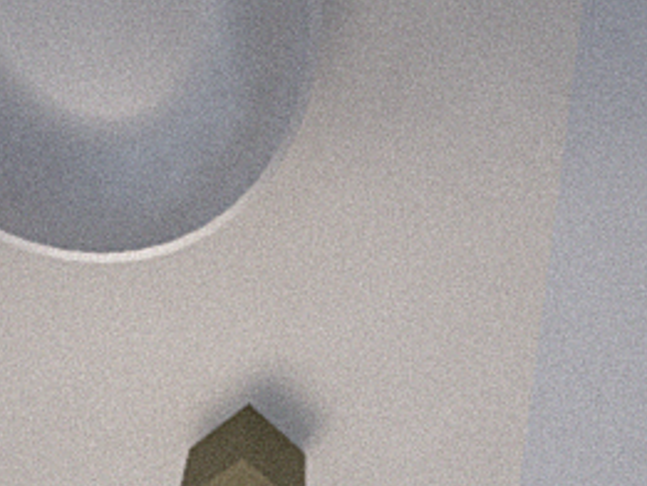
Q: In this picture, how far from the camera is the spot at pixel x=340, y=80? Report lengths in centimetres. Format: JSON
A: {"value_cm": 21.3}
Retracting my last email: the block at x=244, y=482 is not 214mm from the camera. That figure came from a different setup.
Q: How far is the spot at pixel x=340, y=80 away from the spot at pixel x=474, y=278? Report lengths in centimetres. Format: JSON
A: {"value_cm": 9}
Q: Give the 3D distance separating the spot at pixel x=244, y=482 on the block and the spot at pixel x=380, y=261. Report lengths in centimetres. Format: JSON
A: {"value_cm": 10.2}
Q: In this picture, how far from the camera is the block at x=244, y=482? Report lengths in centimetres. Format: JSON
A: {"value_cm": 21.9}
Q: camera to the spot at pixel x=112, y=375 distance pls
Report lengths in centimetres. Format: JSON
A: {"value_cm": 24.4}
